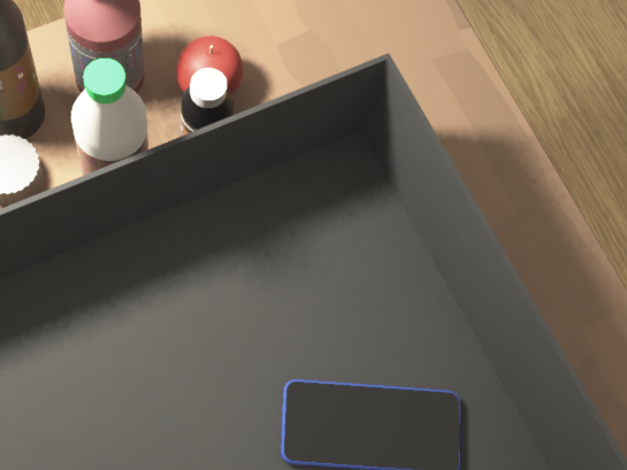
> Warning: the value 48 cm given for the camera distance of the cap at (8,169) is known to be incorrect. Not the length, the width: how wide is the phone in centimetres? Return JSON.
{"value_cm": 7.1}
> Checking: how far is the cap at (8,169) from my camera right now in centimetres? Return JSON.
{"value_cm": 87.2}
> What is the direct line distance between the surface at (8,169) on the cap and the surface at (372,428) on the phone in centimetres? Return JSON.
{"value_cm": 38.6}
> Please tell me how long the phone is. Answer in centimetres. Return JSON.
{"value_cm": 14.8}
